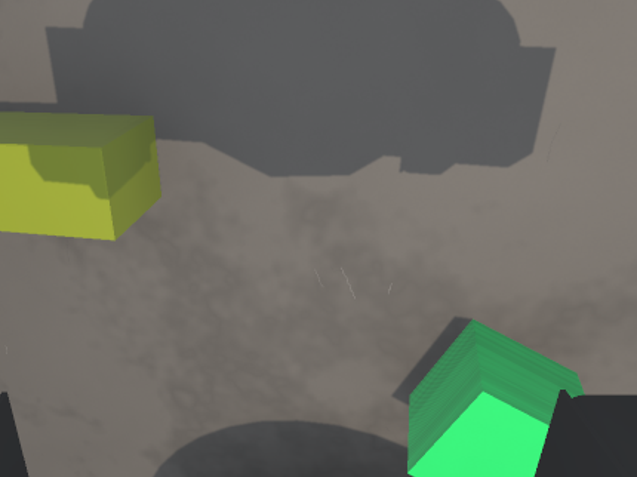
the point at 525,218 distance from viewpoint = 20.6 cm
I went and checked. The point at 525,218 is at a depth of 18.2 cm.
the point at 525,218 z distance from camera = 18.2 cm
